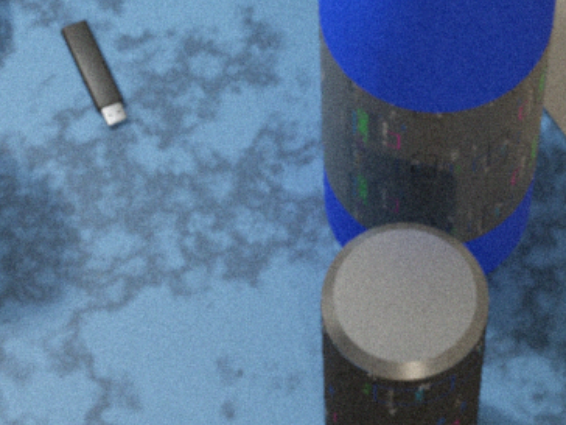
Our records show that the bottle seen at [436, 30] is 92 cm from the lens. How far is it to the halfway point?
46 cm
